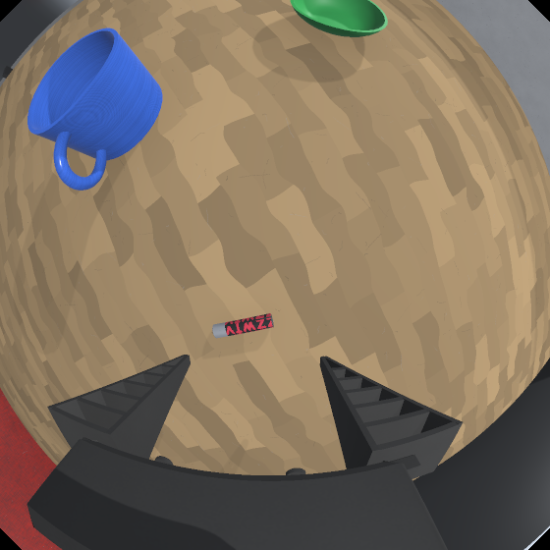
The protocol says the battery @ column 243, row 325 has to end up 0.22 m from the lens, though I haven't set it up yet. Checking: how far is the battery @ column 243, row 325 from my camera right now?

0.16 m

